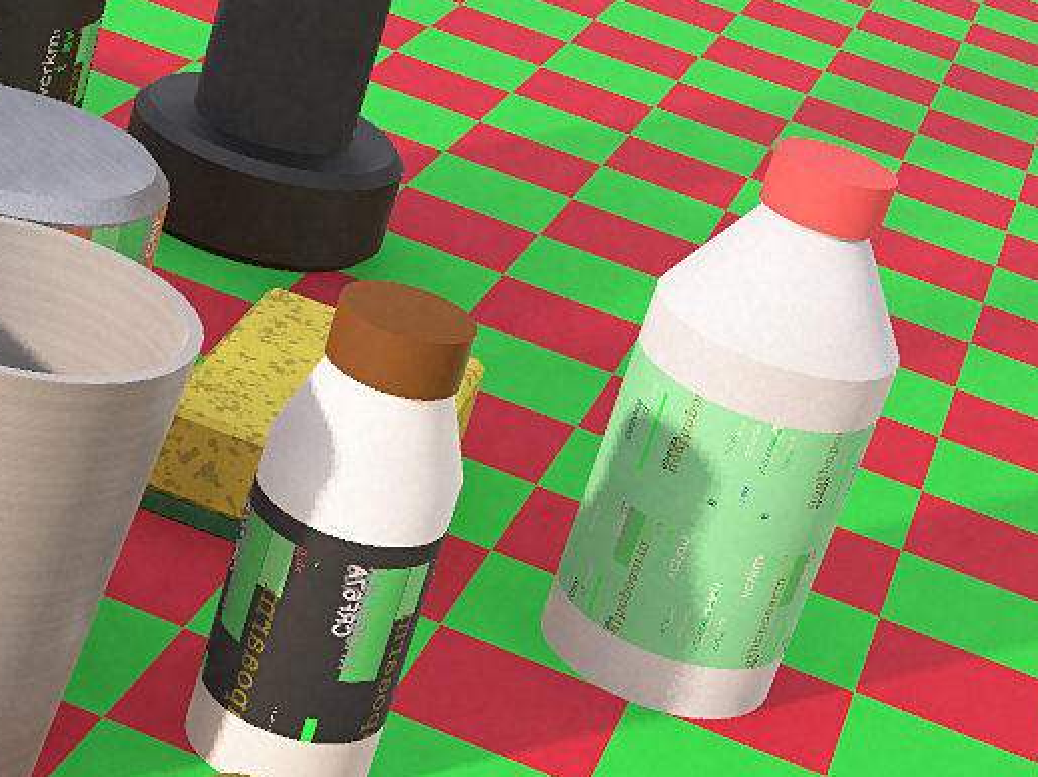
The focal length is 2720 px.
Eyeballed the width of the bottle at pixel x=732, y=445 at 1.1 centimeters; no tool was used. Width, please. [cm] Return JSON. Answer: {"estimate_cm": 6.1}
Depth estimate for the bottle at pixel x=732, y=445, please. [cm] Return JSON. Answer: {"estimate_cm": 64.9}
